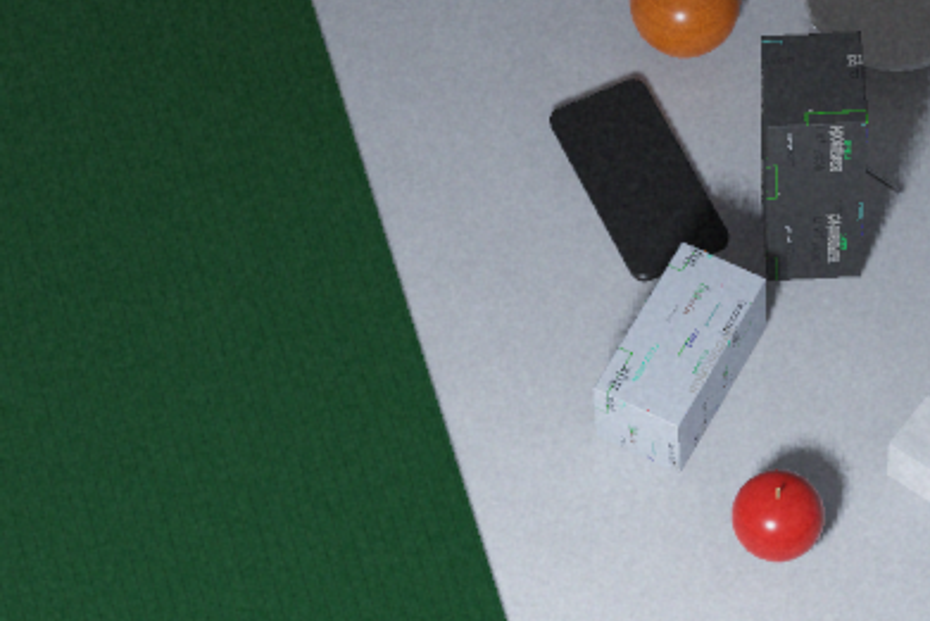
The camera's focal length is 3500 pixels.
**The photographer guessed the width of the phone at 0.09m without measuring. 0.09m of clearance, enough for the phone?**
yes

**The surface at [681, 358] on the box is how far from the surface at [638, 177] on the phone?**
0.19m

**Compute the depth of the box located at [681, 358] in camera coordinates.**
2.32m

